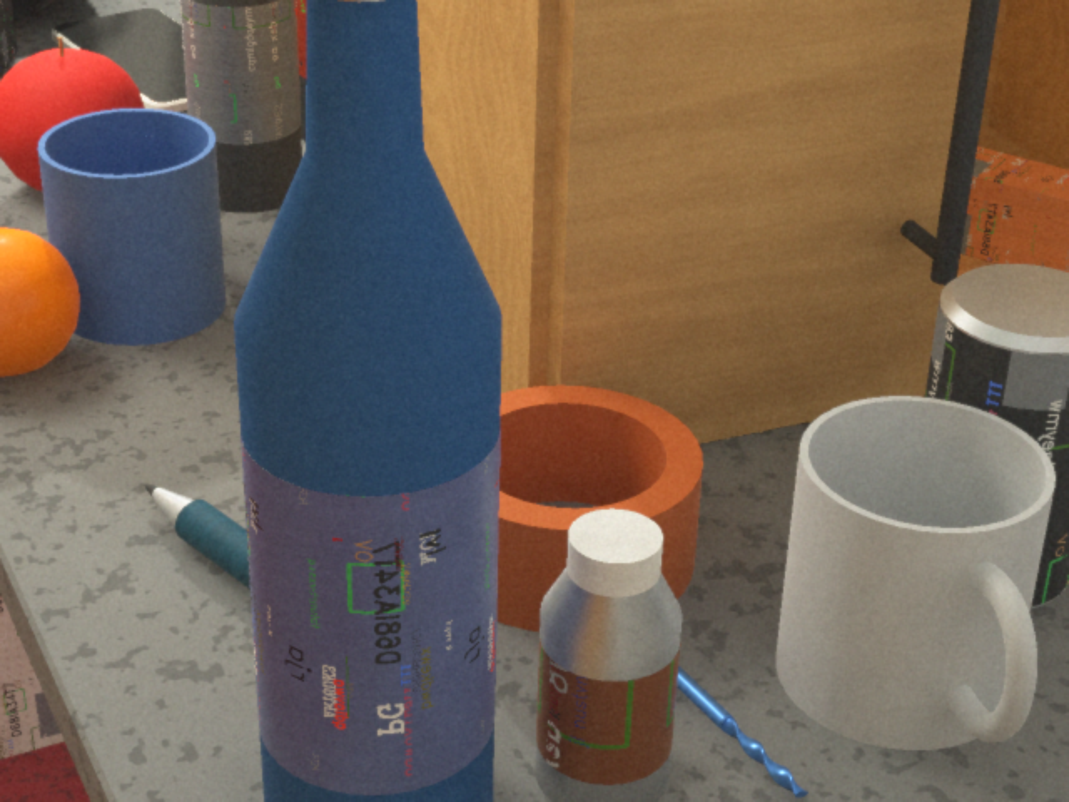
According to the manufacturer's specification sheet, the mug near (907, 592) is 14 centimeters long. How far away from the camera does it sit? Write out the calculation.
Actual size = 14.0 cm (as stated)
Endpoints: (898, 749), (931, 398)
Size in pixels = √((931 − 898)² + (749 − 398)²) = 353 px
Focal length ≈ 1920 px
Distance from the camera = focal length × actual size ÷ size in pixels = 1920 × 14.0 ÷ 353 = 76.1 cm
